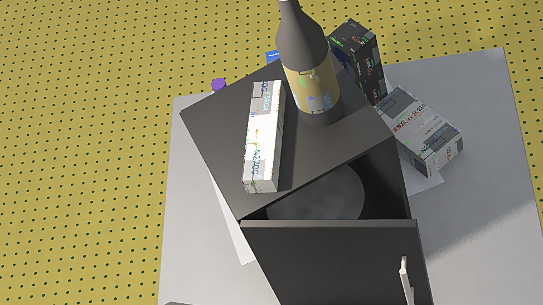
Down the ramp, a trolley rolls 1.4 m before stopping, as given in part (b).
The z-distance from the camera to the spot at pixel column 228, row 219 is 1.79 m.
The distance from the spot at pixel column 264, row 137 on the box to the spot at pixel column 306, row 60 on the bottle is 0.17 m.
